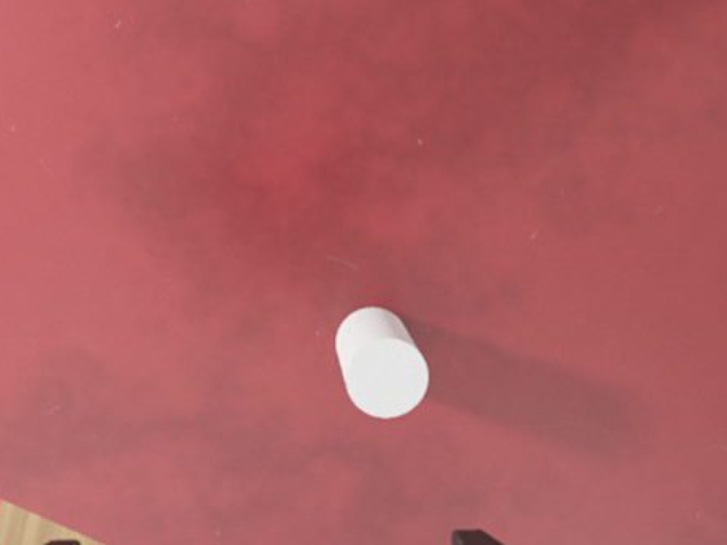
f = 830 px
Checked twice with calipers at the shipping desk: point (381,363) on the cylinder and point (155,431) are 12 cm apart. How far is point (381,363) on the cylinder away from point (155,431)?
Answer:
Straight line: 12 cm.
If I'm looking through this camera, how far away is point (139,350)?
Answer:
Depth: 37 cm.
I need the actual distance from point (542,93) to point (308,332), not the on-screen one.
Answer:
15 cm
